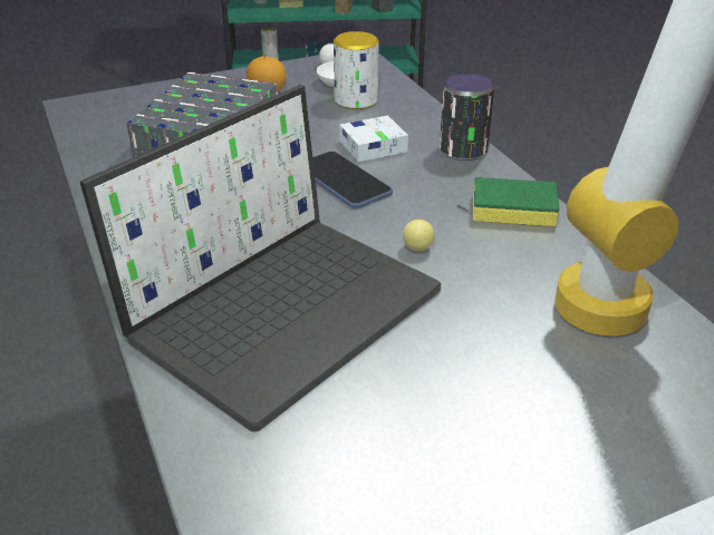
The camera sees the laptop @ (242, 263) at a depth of 99 cm.
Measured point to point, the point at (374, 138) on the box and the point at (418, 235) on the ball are 26.6 cm apart.
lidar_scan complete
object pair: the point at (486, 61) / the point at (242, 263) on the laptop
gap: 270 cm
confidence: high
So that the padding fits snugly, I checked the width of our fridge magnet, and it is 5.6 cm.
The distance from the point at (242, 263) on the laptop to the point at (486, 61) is 270 cm.
